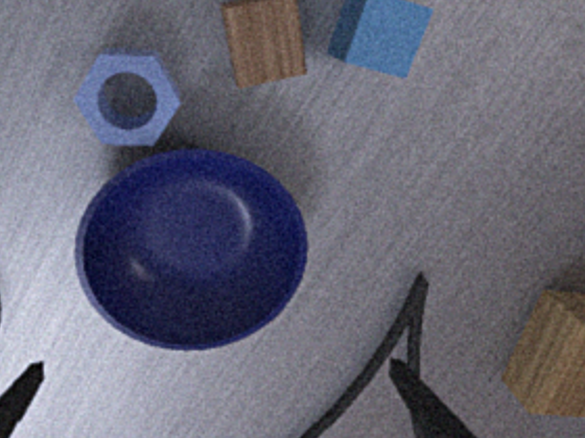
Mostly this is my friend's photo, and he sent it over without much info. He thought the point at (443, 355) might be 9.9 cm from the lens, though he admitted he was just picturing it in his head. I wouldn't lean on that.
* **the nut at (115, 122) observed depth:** 16.4 cm.
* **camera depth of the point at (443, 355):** 26.9 cm.
